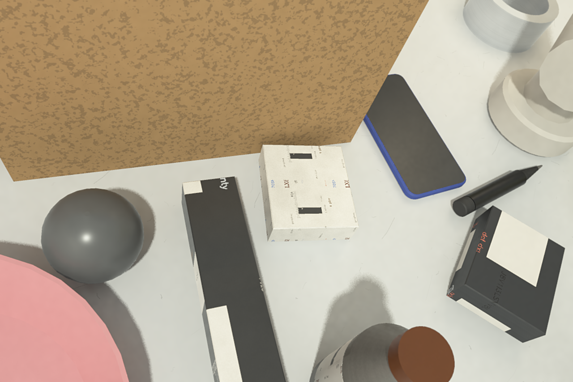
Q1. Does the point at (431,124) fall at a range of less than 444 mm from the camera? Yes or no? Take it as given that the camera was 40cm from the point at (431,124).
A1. Yes

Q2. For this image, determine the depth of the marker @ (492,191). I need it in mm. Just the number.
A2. 366

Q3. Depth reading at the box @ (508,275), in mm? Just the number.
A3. 316

